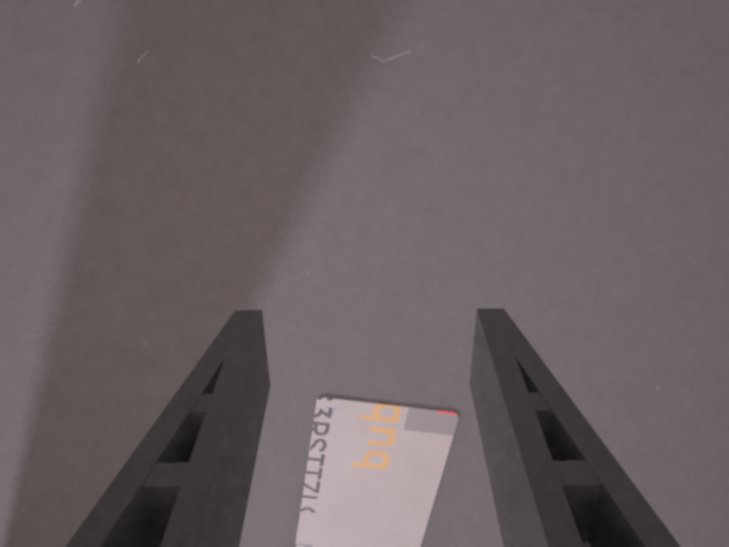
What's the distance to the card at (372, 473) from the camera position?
Approximately 9.7in.
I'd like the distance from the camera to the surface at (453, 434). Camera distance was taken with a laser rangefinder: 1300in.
I think there's been a mix-up: it looks like 9.3in, not 1300in.
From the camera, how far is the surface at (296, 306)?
Estimated at 8.2in.
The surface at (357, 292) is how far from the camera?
The surface at (357, 292) sits about 8.1in away.
